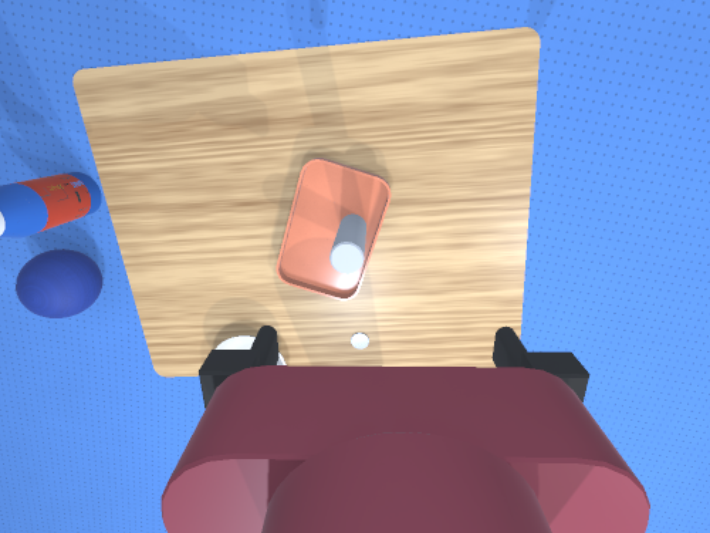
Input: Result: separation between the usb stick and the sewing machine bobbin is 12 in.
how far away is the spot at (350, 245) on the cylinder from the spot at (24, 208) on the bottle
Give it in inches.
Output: approximately 10 in
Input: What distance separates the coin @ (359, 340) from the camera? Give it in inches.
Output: approximately 16.3 in
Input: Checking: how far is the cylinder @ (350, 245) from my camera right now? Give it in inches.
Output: approximately 11.1 in
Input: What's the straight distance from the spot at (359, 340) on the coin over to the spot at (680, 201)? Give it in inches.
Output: approximately 13 in
